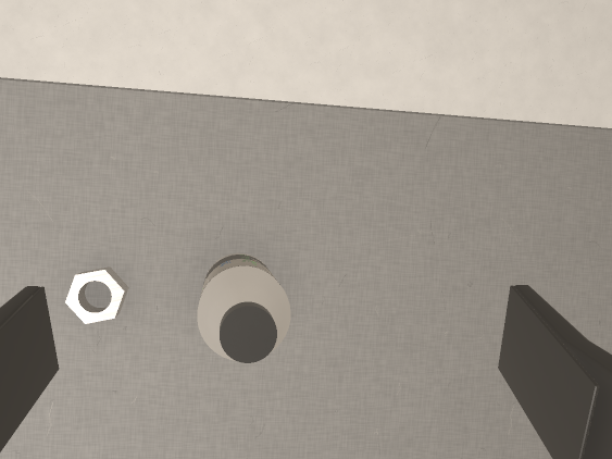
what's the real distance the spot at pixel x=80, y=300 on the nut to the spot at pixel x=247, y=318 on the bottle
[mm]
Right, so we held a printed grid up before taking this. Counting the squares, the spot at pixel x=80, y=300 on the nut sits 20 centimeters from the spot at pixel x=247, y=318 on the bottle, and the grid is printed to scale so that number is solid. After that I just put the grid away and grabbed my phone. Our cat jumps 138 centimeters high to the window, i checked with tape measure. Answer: 200
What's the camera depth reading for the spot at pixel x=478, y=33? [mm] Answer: 1409
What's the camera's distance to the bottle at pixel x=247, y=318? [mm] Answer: 283
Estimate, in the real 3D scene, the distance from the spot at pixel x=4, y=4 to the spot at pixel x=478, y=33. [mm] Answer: 1150
